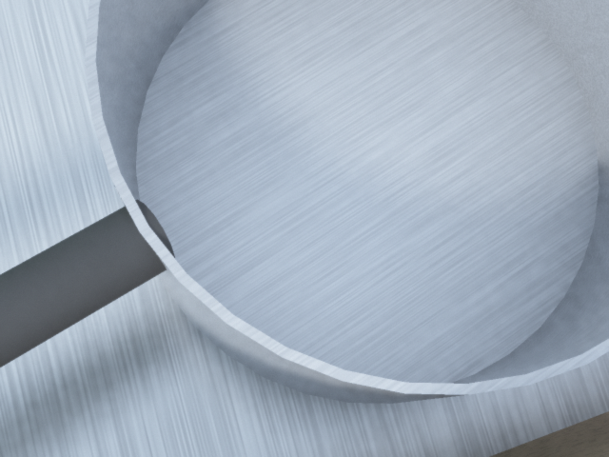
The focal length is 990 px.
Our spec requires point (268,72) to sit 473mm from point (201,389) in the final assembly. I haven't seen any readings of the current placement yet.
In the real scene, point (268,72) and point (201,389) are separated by 130mm, point to point.
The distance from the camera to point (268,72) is 401mm.
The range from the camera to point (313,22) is 408mm.
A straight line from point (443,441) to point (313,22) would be 176mm long.
